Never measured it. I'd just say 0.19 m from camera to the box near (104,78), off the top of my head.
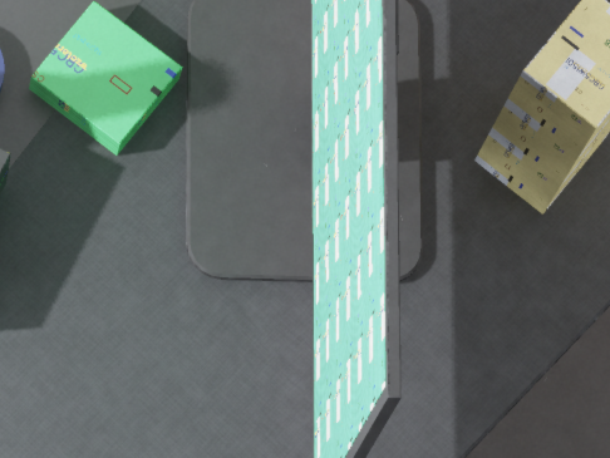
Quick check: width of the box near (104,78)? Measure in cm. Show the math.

Distance ≈ 294.4 cm
Edges: (59, 43), (150, 112)
Apparent size = √((150 − 59)² + (112 − 43)²) = 114 px
Focal length ≈ 4120 px
True size = distance × apparent size ÷ focal length = 294.4 × 114 ÷ 4120 = 8.1 cm
